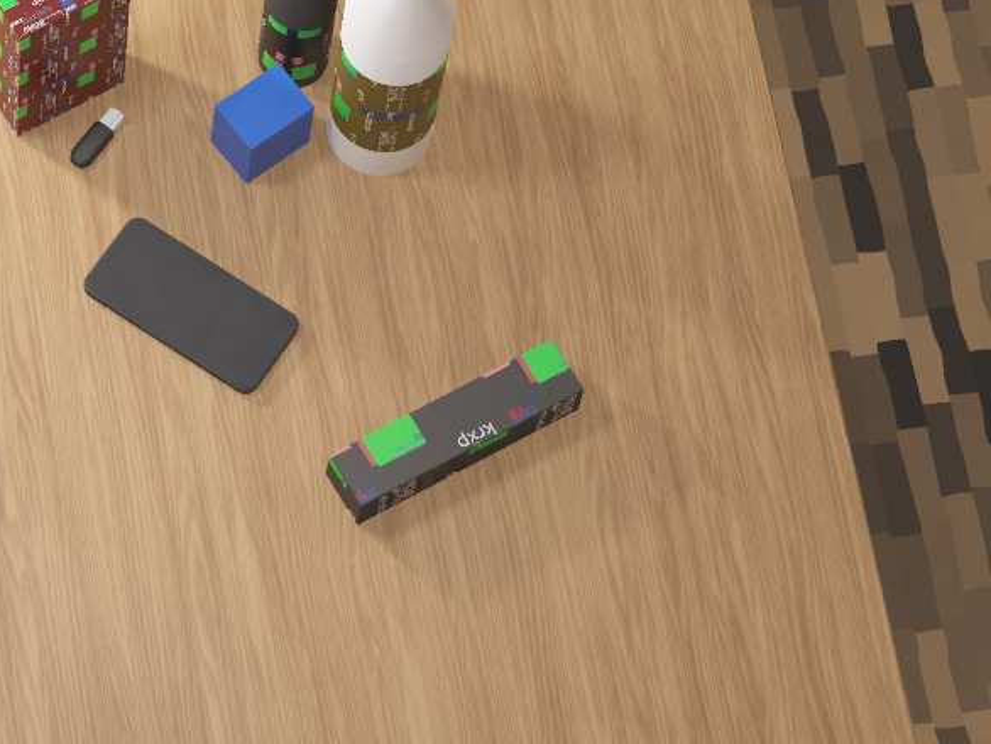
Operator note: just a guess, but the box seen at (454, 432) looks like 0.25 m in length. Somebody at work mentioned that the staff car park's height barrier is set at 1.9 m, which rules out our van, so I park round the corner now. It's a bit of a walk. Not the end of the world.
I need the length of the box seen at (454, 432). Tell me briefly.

0.19 m or so.

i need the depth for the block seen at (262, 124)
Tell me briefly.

About 3.52 m from the camera.

